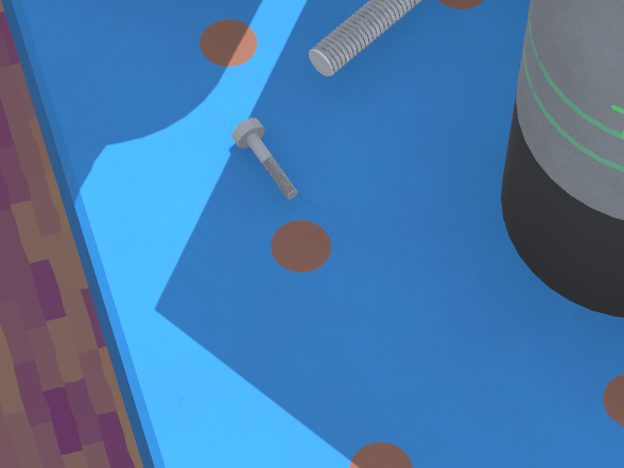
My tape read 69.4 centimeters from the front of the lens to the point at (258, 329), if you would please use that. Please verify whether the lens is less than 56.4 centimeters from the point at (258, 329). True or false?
False.

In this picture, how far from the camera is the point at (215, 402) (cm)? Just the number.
68.2

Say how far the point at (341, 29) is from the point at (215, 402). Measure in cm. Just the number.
11.9

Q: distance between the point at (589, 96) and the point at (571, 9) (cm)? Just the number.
2.7

